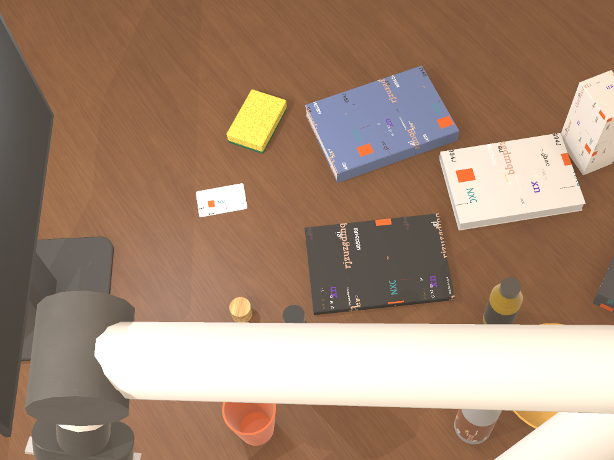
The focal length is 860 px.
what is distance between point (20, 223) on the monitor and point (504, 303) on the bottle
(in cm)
~72.9cm

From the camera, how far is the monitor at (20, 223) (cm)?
~127.3cm

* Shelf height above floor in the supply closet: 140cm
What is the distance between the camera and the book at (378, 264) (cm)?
~144cm

